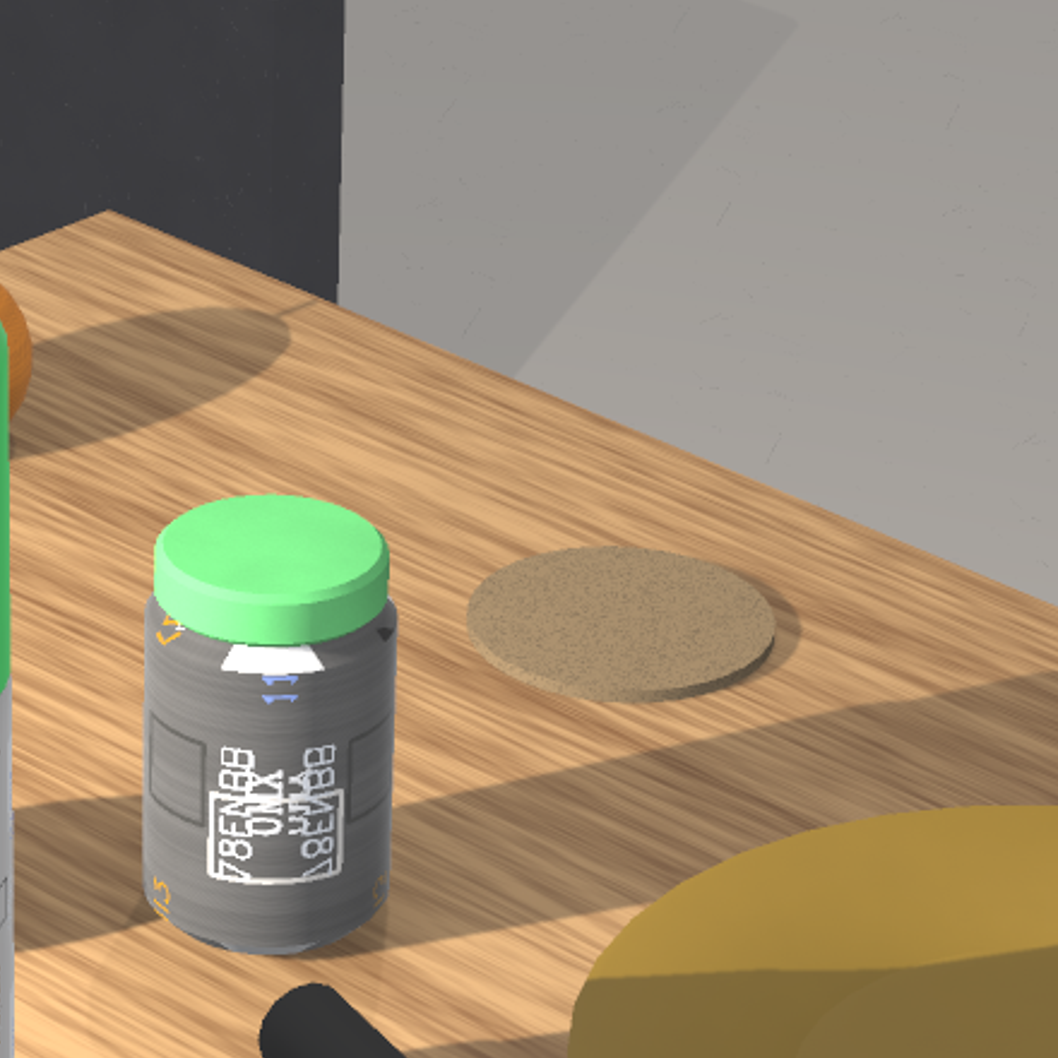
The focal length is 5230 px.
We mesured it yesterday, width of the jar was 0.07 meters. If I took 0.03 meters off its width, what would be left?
0.04 meters
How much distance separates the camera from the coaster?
1.68 meters
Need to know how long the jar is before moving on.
0.13 meters
